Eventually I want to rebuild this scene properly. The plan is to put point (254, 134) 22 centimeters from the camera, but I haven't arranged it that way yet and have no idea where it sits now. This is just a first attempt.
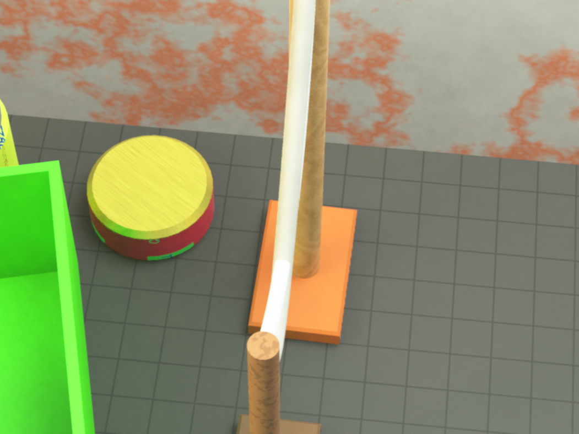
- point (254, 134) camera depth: 171 centimeters
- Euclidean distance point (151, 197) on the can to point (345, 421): 20 centimeters
